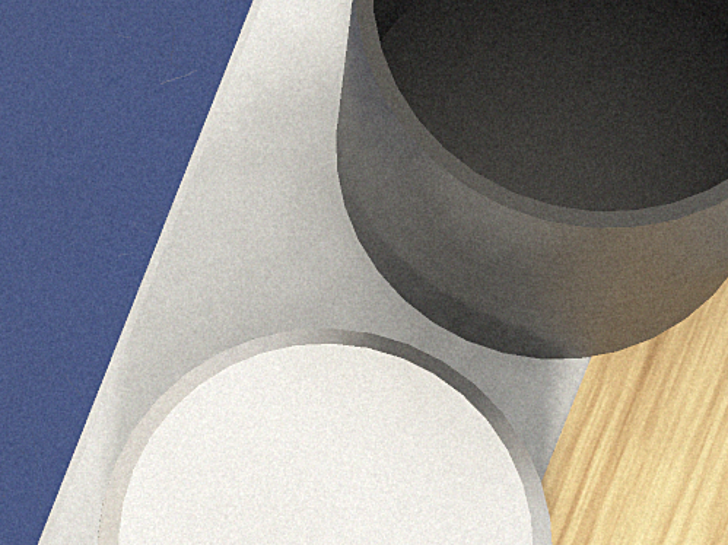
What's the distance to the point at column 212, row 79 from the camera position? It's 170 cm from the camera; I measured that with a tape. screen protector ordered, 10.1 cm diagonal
170 cm
